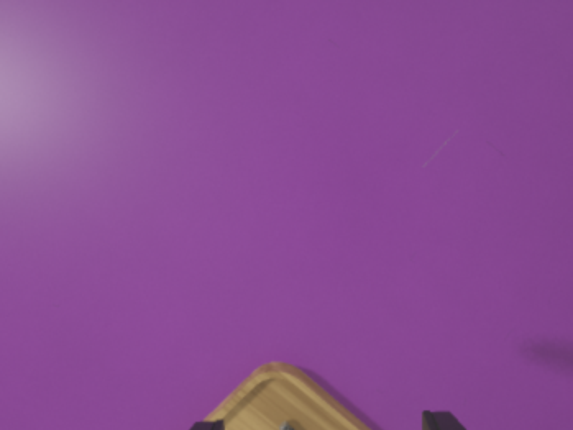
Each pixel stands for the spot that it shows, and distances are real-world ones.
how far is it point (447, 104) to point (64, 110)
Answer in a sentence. Measured in 3D, the distance from point (447, 104) to point (64, 110) is 18.3 cm.
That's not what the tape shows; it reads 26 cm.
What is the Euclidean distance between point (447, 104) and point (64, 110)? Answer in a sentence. The segment joining point (447, 104) and point (64, 110) has a length of 26 cm.
